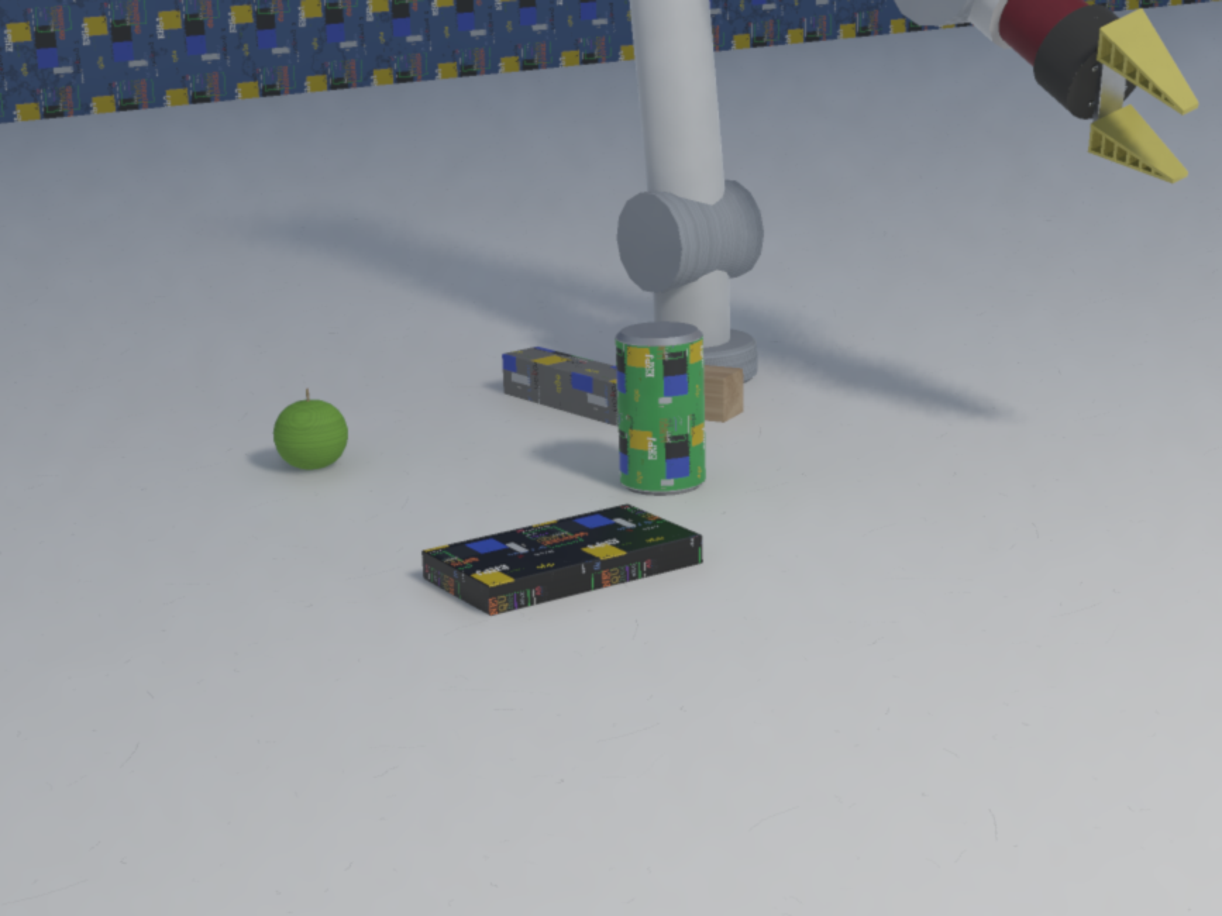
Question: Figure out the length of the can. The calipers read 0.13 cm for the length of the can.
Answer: Roughly 0.13 m. The 0.13 cm figure must have the wrong number or unit.

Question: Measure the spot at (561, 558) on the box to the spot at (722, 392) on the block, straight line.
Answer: 0.43 m

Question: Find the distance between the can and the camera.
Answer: 1.53 m

